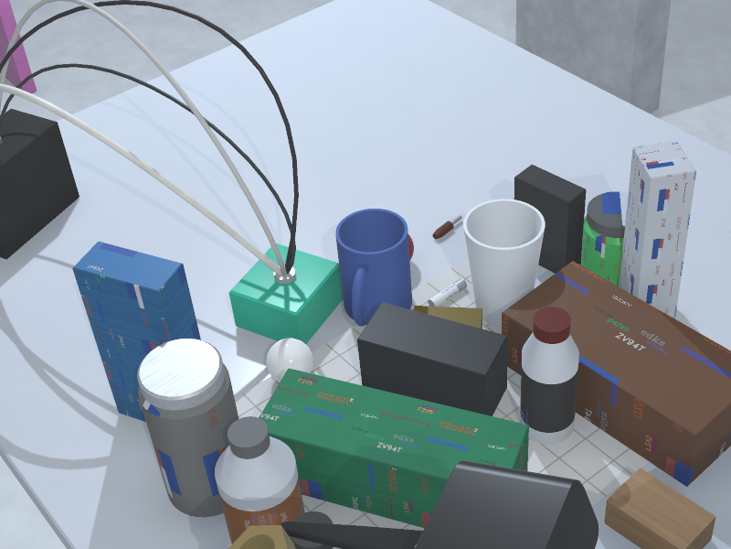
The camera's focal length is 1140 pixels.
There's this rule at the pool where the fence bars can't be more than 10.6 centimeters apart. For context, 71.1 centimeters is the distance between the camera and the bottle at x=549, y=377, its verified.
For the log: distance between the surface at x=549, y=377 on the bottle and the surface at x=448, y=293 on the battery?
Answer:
Roughly 16.6 centimeters.
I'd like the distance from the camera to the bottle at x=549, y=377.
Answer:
71.1 centimeters.
